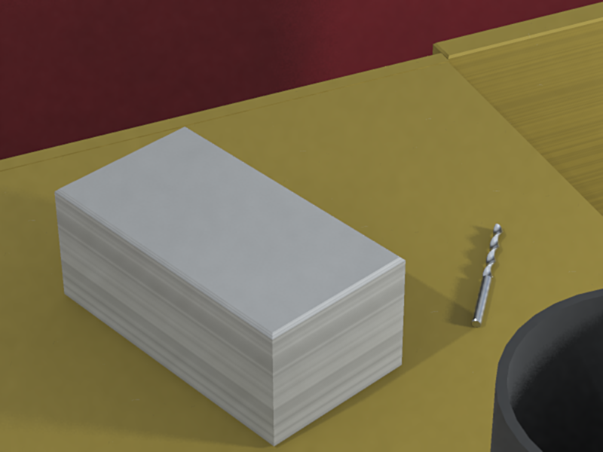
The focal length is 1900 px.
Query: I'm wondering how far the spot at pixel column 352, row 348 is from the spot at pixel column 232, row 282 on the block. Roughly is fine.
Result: About 0.05 meters
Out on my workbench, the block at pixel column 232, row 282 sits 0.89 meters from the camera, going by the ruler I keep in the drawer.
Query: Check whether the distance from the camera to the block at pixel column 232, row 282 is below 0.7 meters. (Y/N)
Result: N
